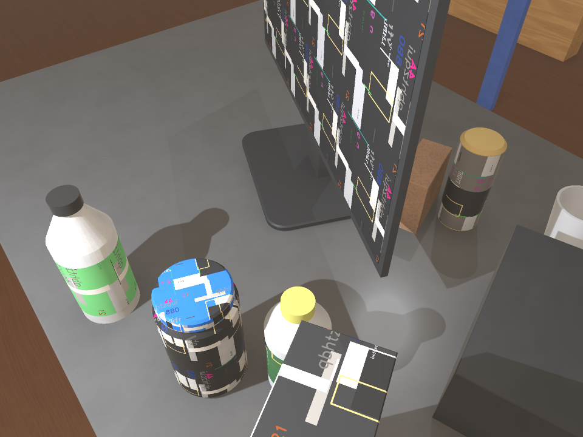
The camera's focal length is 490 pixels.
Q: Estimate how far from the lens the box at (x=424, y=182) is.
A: 0.589 m
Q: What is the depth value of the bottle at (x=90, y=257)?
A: 0.473 m
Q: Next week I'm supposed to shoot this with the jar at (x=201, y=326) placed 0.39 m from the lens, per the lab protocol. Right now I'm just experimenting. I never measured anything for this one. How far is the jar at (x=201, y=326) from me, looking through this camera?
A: 0.397 m
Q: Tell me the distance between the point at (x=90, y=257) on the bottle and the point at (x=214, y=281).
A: 0.14 m
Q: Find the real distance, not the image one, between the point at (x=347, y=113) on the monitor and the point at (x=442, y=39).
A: 2.241 m
